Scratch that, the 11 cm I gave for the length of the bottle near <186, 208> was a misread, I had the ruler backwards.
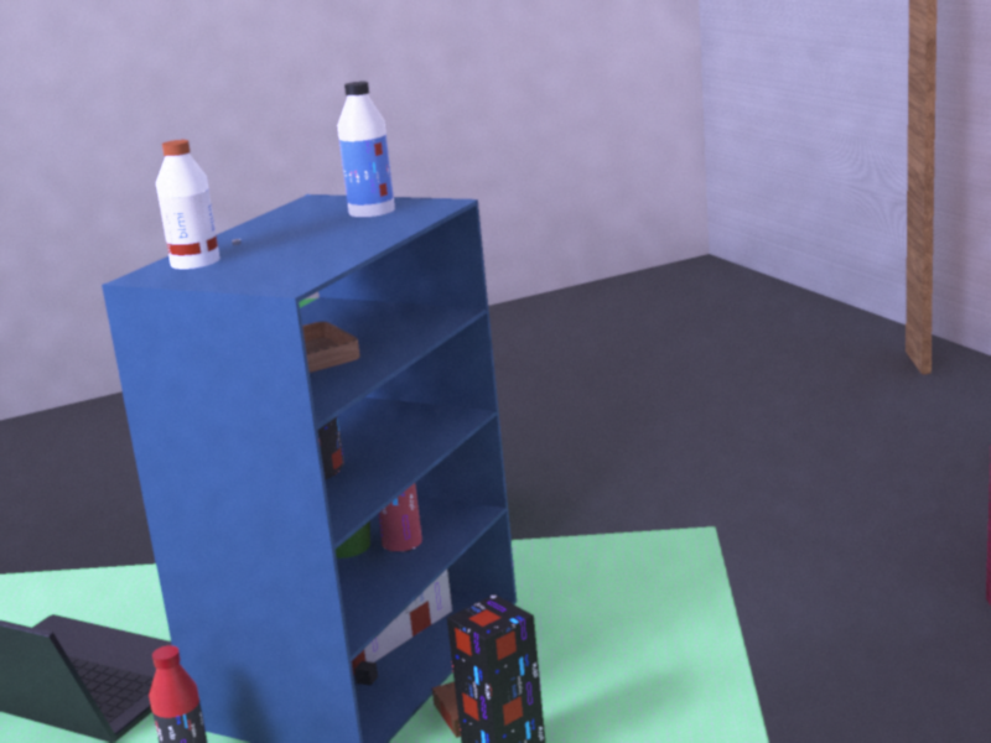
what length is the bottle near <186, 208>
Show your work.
Distance ≈ 162.5 cm
Edge pixels: (174, 140), (196, 267)
Span in pixels = √((196 − 174)² + (267 − 140)²) = 129 px
Focal length ≈ 1430 px
Actual span = distance × span in pixels / focal length = 162.5 × 129 / 1430 = 14.7 cm
